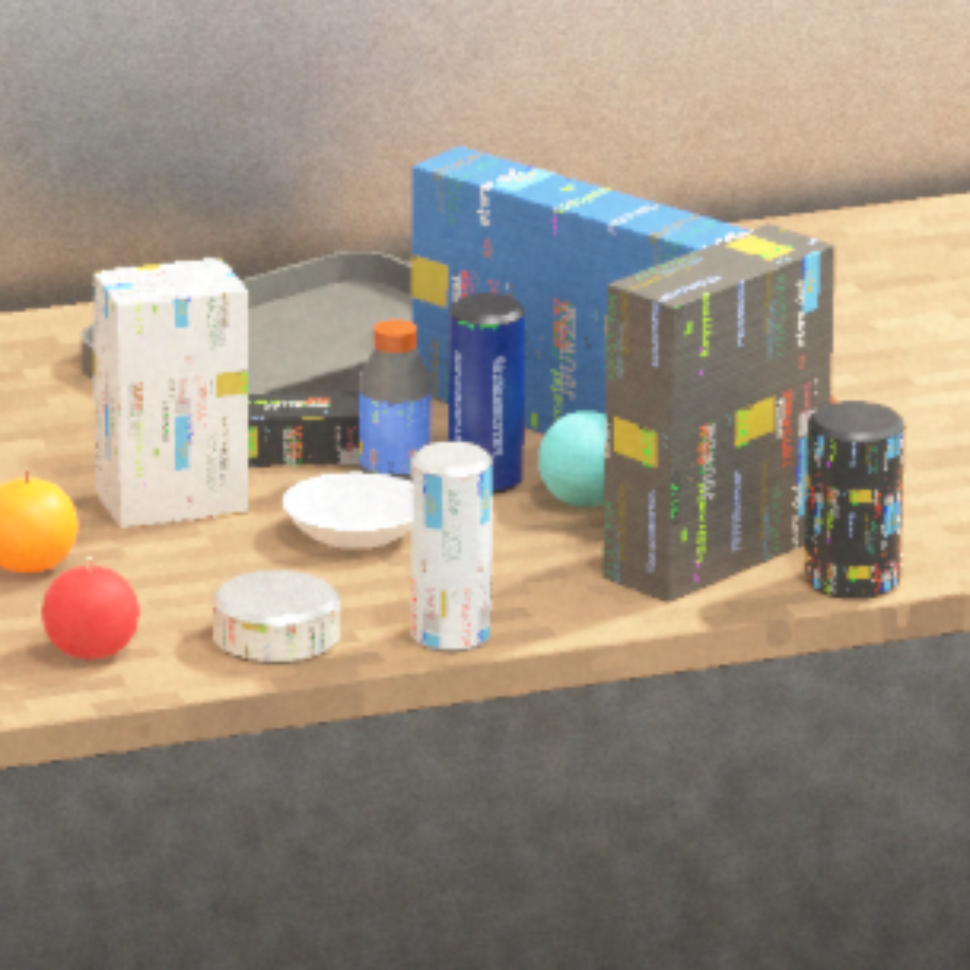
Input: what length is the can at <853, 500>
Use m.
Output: about 0.13 meters
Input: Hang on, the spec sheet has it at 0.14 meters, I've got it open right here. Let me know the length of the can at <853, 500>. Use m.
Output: 0.14 meters
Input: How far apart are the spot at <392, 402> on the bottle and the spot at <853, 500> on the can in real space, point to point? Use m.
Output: about 0.38 meters
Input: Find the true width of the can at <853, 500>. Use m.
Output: about 0.07 meters
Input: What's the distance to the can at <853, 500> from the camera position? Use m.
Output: about 5.42 meters
